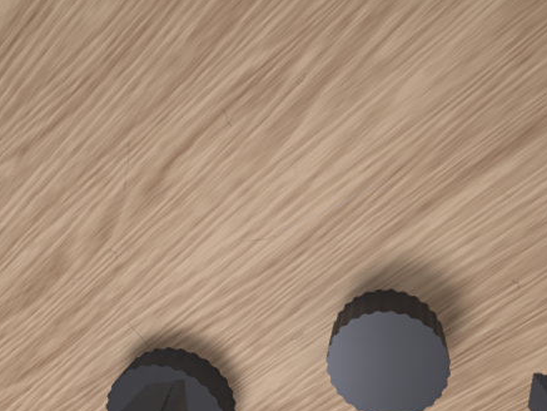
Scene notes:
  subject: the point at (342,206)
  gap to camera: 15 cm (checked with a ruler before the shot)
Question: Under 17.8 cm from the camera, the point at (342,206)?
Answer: Yes.

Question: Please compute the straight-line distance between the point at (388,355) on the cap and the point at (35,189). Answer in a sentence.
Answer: As the crow flies, the point at (388,355) on the cap to the point at (35,189) is 13.5 cm.

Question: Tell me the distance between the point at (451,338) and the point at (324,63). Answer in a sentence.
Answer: As the crow flies, the point at (451,338) to the point at (324,63) is 9.9 cm.

